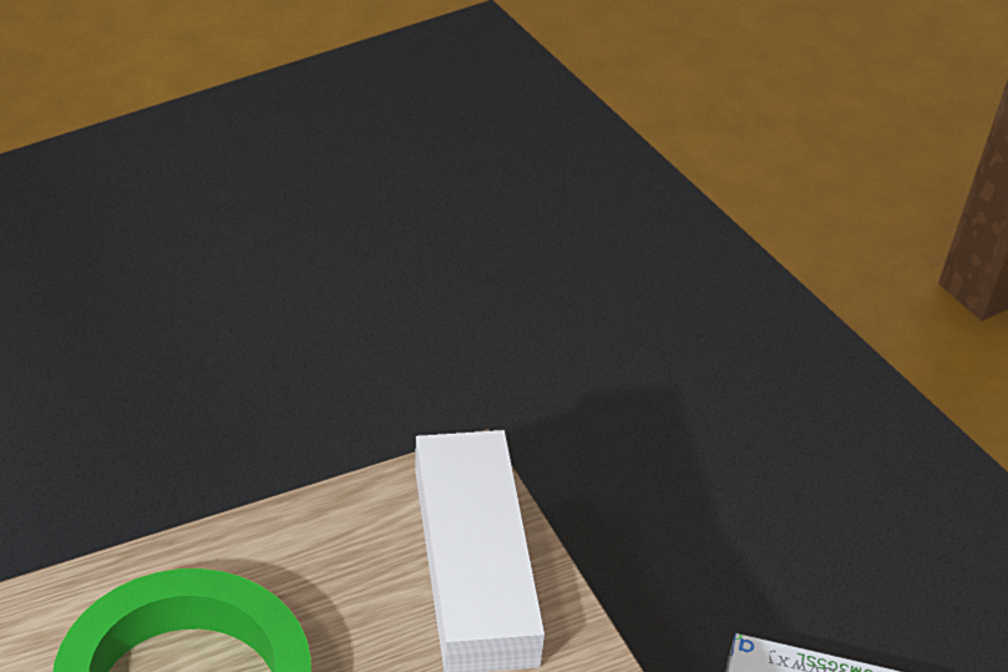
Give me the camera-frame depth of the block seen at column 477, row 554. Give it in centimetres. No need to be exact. around 71 cm
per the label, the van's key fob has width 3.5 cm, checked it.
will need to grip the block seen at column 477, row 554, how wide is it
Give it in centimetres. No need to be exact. around 4 cm
